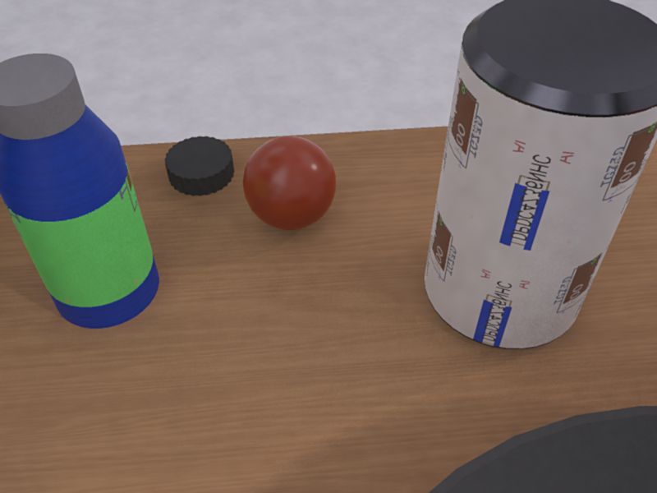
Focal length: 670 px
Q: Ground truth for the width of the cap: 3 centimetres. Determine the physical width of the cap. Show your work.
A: True size = 3.0 cm (as stated)
No estimate is needed, so the answer is 3.0 cm.
